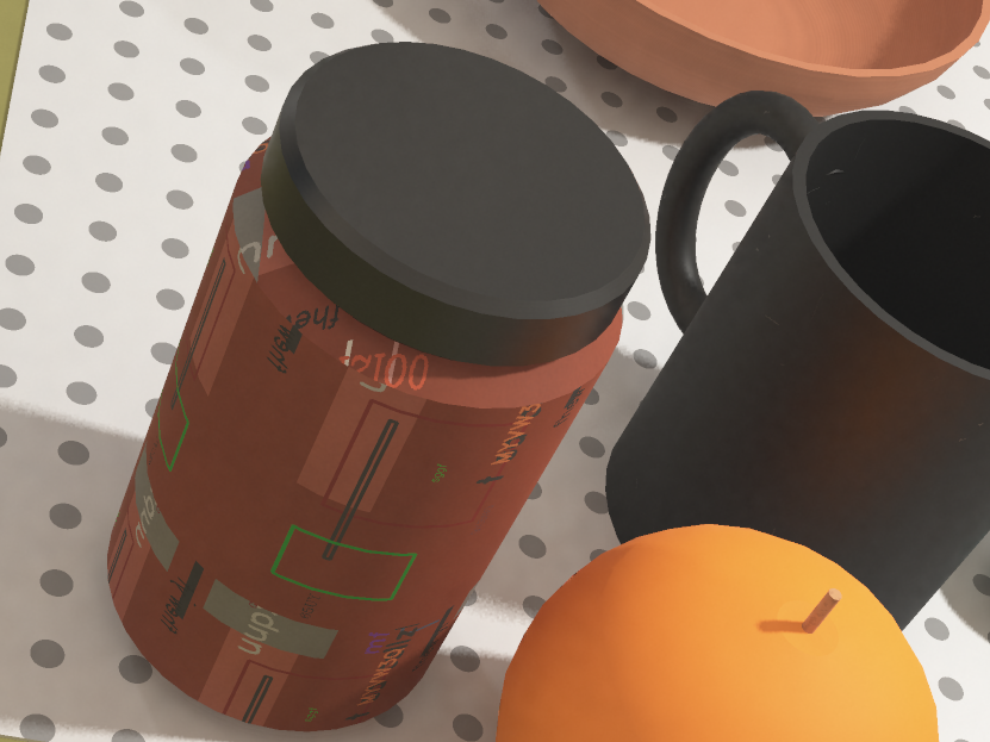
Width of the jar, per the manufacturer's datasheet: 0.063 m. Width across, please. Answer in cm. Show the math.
Real size ≈ 6.3 cm (from the question)
So the width is 6.3 cm.
